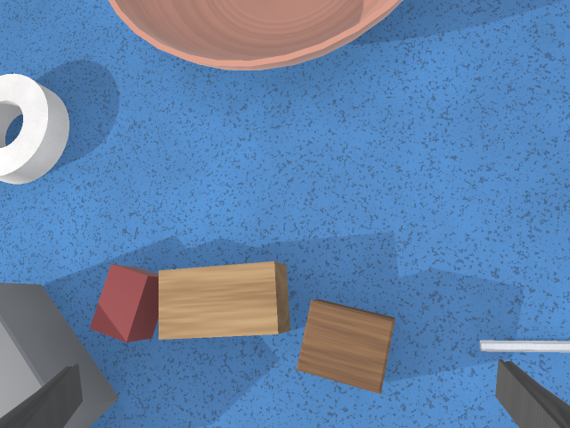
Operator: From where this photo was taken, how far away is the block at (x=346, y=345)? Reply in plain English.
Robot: Around 205 millimetres.
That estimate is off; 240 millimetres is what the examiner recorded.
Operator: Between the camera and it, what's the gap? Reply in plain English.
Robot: 240 millimetres from the camera.
